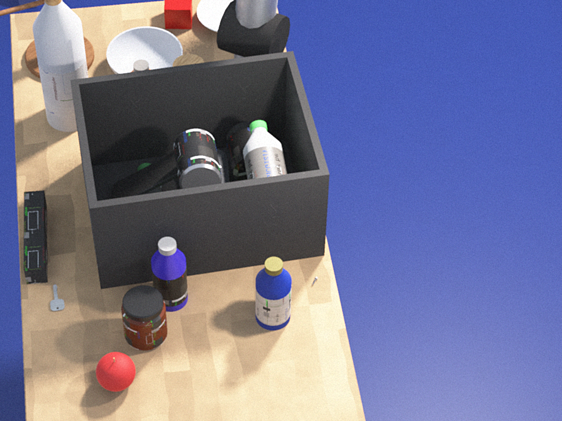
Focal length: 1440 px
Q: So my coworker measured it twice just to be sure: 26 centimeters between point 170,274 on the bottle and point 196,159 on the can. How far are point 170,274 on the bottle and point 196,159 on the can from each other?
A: 26 centimeters
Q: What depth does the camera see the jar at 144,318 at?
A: Roughly 295 centimeters
